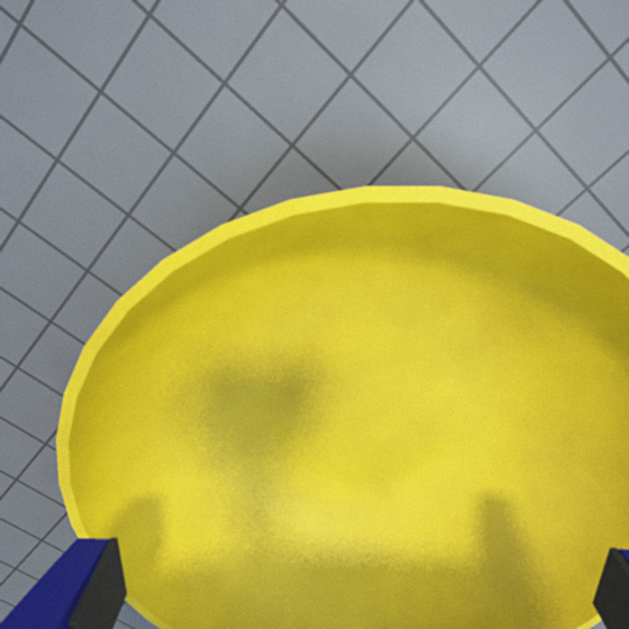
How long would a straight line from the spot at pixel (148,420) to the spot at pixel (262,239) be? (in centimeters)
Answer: In the real scene, the spot at pixel (148,420) and the spot at pixel (262,239) are separated by 7.1cm, point to point.
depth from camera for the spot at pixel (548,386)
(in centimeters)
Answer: The distance between the lens and the spot at pixel (548,386) is 15.6cm.
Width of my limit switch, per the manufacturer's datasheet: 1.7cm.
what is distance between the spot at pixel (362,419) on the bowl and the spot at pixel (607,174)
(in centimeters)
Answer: The vector from the spot at pixel (362,419) on the bowl to the spot at pixel (607,174) has a length of 10.6cm.
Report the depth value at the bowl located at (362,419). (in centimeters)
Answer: The distance between the lens and the bowl located at (362,419) is 17.2cm.
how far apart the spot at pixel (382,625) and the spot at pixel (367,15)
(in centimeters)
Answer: The direct distance between the spot at pixel (382,625) and the spot at pixel (367,15) works out to 19.6cm.
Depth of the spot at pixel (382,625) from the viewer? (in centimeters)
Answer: The range from the camera to the spot at pixel (382,625) is 17.9cm.
